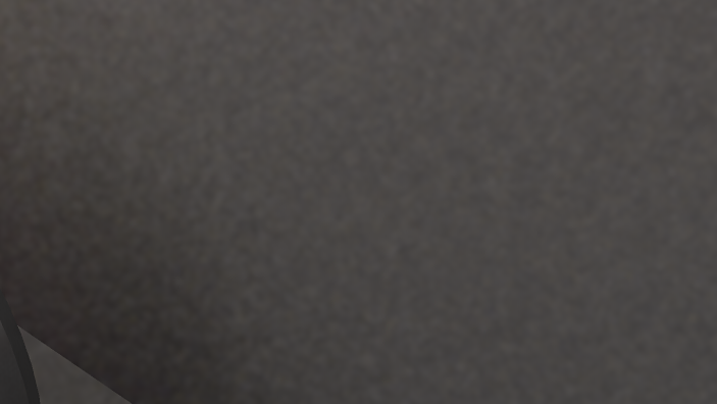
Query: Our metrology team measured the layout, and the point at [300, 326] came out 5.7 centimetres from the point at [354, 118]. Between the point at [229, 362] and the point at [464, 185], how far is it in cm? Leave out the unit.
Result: 10
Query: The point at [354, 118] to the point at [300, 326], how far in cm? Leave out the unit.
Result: 5.7
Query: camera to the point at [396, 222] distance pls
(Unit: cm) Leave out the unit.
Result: 53.2
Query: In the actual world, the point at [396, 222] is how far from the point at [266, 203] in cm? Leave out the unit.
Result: 3.8
